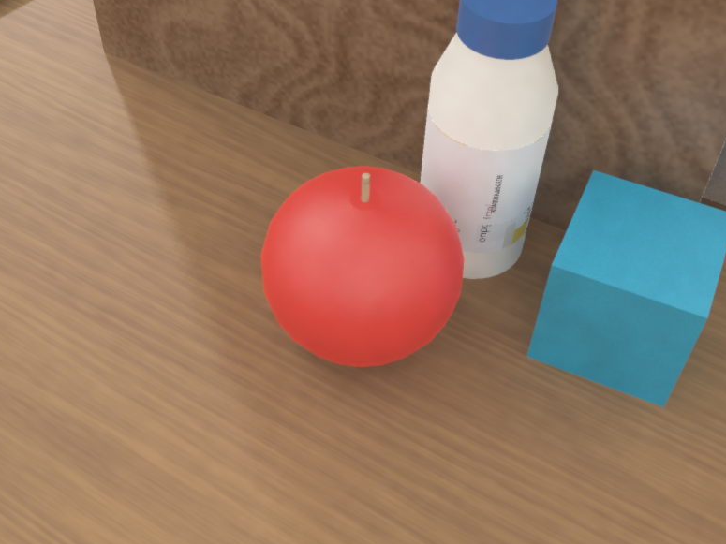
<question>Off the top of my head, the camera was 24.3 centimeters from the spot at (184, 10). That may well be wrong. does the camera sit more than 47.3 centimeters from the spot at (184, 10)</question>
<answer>nope</answer>
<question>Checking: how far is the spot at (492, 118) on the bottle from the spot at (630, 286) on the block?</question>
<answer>6.9 centimeters</answer>
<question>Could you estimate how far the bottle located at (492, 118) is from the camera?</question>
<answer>30.3 centimeters</answer>
